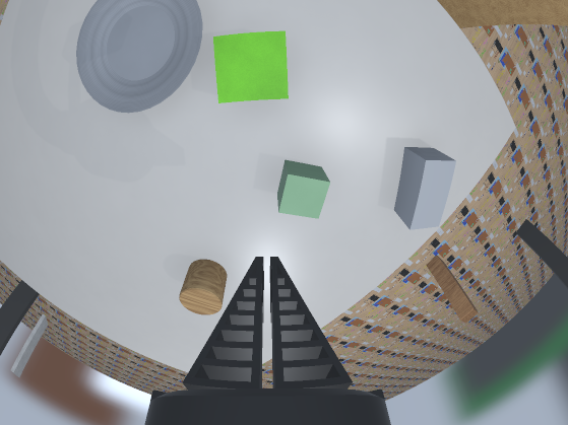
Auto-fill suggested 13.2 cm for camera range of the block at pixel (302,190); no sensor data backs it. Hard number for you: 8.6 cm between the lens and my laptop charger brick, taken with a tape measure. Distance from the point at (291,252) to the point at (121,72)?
around 29.4 cm
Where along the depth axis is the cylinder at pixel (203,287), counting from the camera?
around 27.1 cm
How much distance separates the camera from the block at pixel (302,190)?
around 22.4 cm
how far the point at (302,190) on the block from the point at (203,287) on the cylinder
around 16.4 cm
